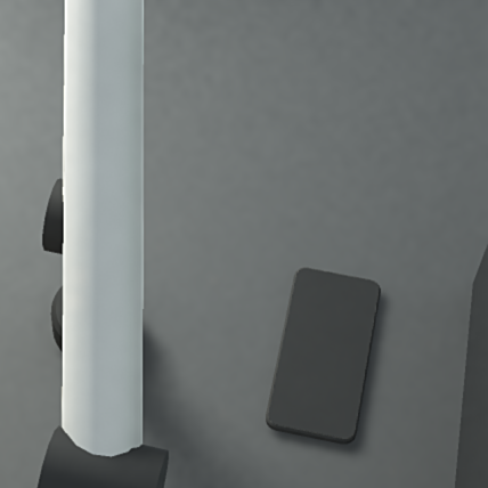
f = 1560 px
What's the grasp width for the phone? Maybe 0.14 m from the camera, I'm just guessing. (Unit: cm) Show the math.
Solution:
Depth ≈ 122.6 cm
Endpoints: (279, 346), (367, 364)
Apparent size = √((367 − 279)² + (364 − 346)²) = 90 px
Actual size = depth × apparent size ÷ focal length = 122.6 × 90 ÷ 1560 = 7.1 cm
